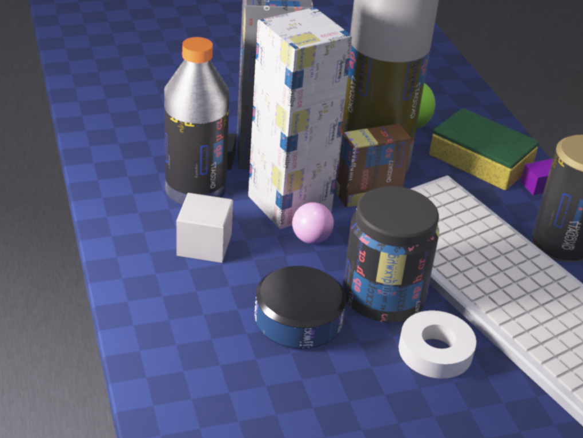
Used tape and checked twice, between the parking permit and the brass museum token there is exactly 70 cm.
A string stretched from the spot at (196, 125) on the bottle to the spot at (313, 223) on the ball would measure 16 cm.
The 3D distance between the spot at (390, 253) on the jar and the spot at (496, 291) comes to 15 cm.
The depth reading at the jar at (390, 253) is 90 cm.
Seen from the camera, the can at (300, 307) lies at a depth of 92 cm.
